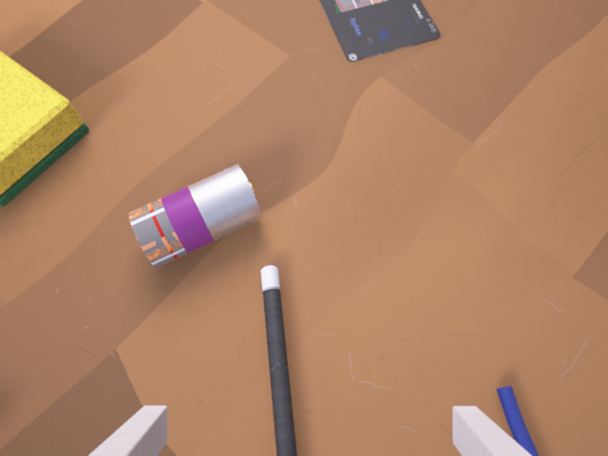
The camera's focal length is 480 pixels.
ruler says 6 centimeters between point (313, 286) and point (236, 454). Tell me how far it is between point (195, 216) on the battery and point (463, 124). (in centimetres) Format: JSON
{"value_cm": 11.6}
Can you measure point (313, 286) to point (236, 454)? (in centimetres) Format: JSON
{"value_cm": 6}
